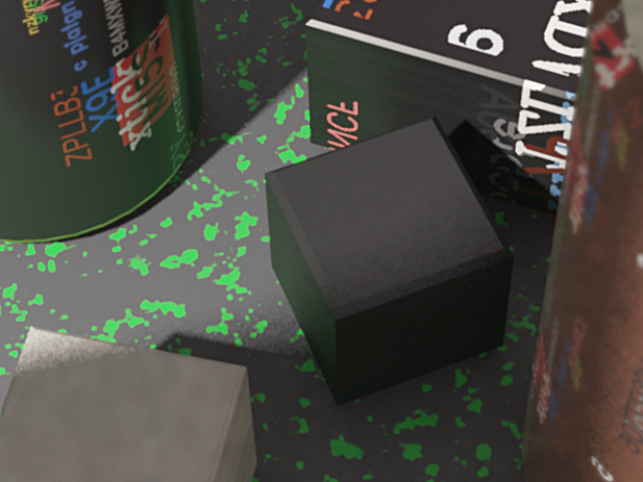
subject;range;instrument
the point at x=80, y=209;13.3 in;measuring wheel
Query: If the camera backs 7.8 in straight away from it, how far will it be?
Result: 21.1 in
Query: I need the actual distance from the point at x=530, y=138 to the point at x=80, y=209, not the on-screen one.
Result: 3.3 in
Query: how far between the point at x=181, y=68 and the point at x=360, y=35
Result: 1.3 in
